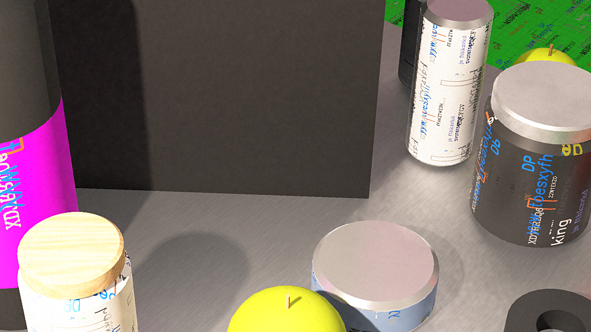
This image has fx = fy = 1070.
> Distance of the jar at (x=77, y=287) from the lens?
around 22in
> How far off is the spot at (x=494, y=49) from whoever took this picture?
around 87.4in
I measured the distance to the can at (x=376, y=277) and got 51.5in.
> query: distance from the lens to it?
51.5in
